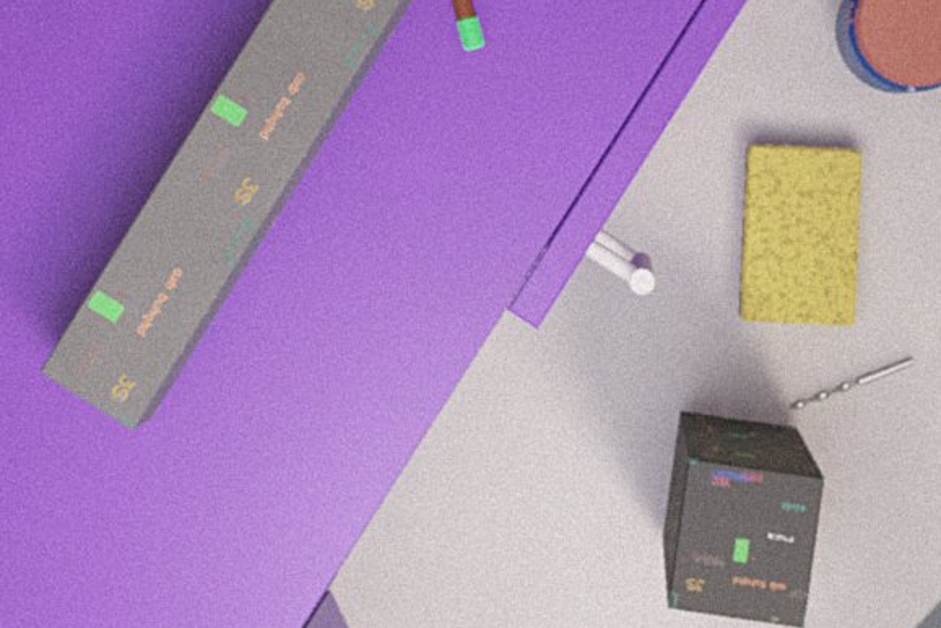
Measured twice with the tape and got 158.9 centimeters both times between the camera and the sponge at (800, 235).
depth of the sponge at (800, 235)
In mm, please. 1589 mm.
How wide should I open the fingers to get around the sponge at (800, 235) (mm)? 74 mm.
